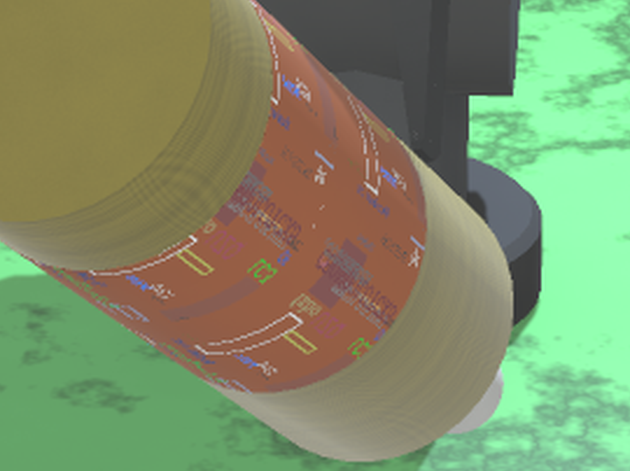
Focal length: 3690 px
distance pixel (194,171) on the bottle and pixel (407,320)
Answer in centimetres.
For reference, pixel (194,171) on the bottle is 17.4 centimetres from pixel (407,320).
That's given as 17.4 centimetres.
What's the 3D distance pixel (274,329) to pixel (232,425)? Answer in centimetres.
38.2 centimetres
